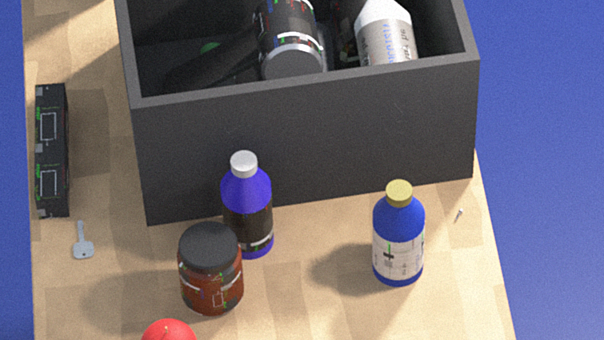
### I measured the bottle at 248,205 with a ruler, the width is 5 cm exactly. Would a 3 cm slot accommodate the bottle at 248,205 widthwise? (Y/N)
N.

